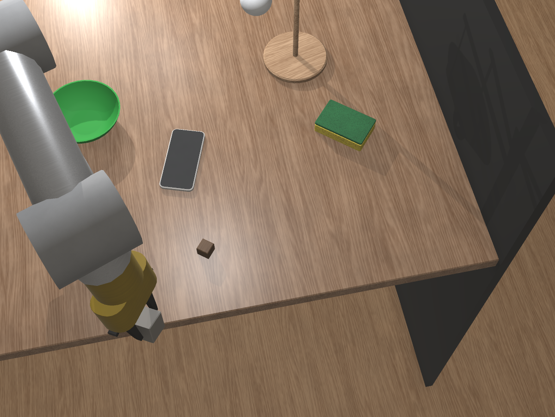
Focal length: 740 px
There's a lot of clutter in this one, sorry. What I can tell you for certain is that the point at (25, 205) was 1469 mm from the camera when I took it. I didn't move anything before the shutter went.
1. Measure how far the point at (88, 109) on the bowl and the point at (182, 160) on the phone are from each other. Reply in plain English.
Straight-line distance, the point at (88, 109) on the bowl to the point at (182, 160) on the phone: 249 mm.
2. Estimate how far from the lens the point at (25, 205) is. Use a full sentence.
The point at (25, 205) is at a depth of 1469 mm.
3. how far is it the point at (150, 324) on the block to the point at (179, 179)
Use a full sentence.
From the point at (150, 324) on the block to the point at (179, 179) it is 468 mm.
